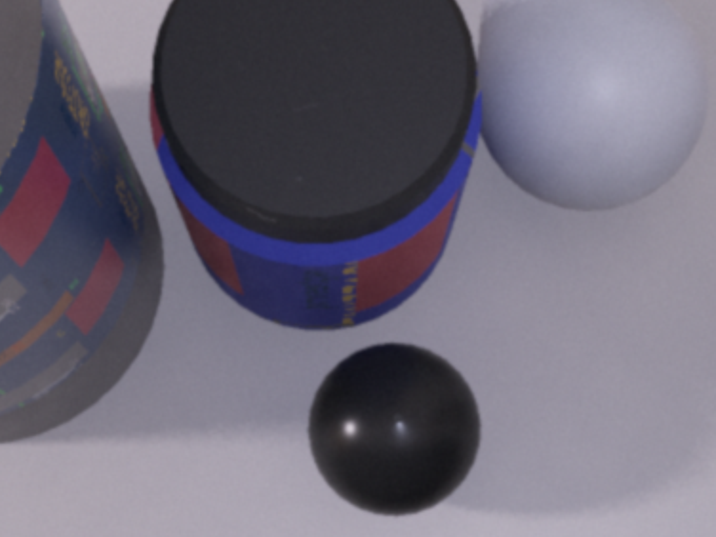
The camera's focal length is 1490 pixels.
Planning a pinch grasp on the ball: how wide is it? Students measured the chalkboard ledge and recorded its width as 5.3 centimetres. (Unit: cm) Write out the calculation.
Depth ~ 33.3 cm
Edges: (309, 429), (480, 429)
Size in pixels = 480 - 309 = 171 px
Physical size = depth * size in pixels / focal length = 33.3 * 171 / 1490 = 3.8 cm
